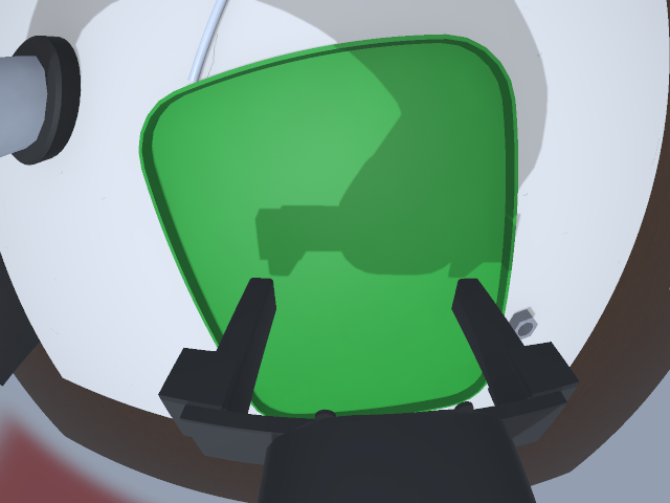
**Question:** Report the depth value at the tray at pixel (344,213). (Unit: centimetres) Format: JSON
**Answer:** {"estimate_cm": 15}

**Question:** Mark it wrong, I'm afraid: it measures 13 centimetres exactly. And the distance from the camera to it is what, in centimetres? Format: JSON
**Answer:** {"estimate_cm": 13}

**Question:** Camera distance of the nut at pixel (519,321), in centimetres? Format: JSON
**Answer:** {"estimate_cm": 15}

